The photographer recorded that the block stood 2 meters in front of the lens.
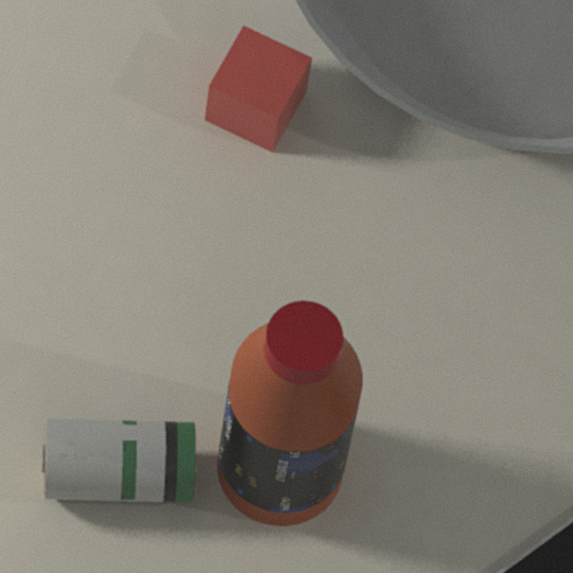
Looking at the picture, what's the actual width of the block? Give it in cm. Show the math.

Distance from the camera = 200.0 cm, as given
Endpoints: (219, 70), (297, 107)
Span in the image = sqrt((297 - 219)**2 + (107 - 70)**2) = 86 px
Focal length ~ 4760 px
Real span = distance from the camera * span in the image / focal length = 200.0 * 86 / 4760 = 3.6 cm
